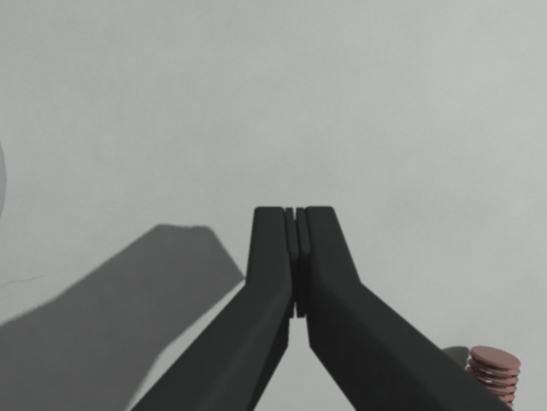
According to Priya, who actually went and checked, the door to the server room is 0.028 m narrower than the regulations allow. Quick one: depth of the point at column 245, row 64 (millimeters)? 135 millimetres
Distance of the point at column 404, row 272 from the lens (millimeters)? 160 millimetres
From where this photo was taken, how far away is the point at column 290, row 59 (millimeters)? 139 millimetres
